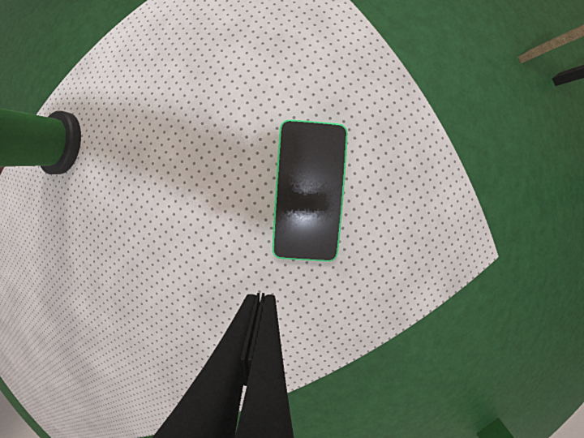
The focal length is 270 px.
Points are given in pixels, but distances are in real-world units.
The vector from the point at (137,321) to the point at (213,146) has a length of 0.255 m.
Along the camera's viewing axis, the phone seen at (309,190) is 0.274 m out.
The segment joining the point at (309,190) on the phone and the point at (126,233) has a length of 0.23 m.
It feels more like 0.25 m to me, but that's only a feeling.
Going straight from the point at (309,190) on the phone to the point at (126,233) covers 0.23 m.
